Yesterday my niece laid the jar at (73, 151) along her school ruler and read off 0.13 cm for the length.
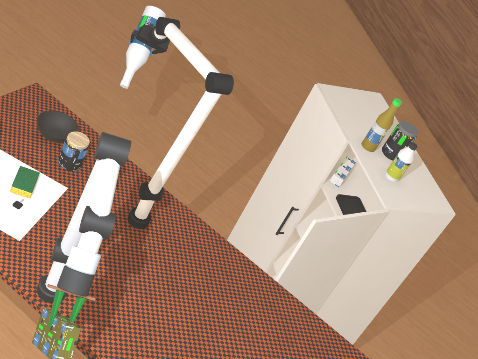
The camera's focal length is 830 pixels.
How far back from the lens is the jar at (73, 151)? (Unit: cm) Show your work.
0.13 cm can't be right, so I'll go by the picture.
Physical size ≈ 13.4 cm
Opposite edges: (67, 169), (81, 132)
Size in pixels = √((81 − 67)² + (169 − 132)²) = 40 px
Distance from the camera = focal length × physical size ÷ size in pixels = 830 × 13.4 ÷ 40 = 278.1 cm
